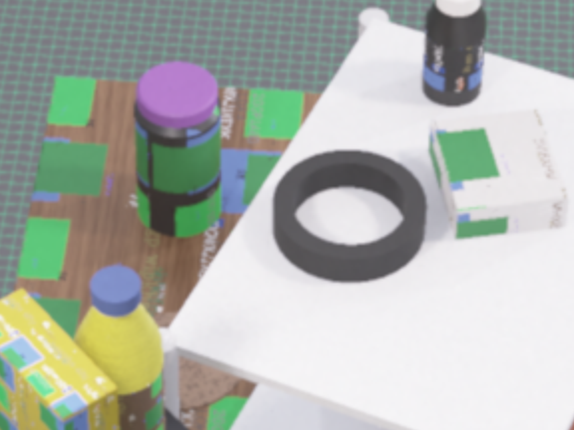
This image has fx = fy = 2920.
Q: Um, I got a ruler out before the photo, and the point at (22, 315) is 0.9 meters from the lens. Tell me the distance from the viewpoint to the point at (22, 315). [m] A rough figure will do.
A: 0.9
